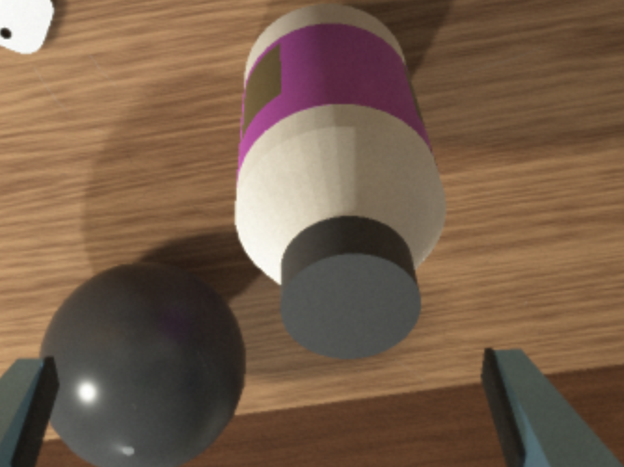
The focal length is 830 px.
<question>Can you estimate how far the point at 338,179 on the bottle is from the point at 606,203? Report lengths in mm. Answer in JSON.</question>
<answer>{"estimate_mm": 150}</answer>
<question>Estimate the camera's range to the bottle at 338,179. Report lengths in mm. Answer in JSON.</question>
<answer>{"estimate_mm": 185}</answer>
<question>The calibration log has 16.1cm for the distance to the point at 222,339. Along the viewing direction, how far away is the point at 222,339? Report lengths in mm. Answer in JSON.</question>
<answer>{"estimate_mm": 161}</answer>
